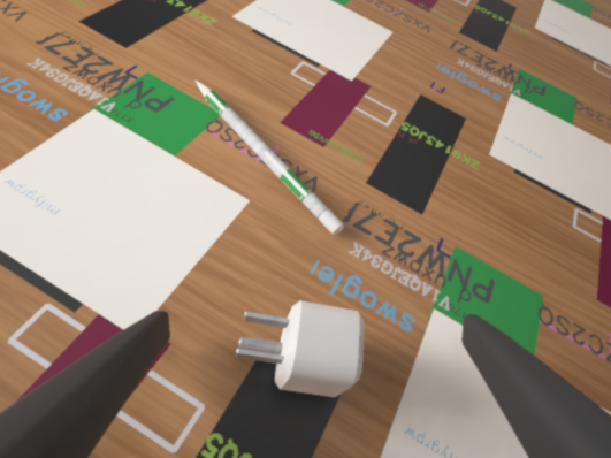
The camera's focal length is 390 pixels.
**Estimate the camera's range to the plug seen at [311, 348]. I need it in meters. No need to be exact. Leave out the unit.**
0.13

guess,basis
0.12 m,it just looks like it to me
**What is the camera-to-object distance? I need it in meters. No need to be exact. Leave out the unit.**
0.13

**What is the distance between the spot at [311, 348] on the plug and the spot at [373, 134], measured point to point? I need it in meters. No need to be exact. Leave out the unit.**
0.15

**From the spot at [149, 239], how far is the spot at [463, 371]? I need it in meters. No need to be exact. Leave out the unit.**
0.15

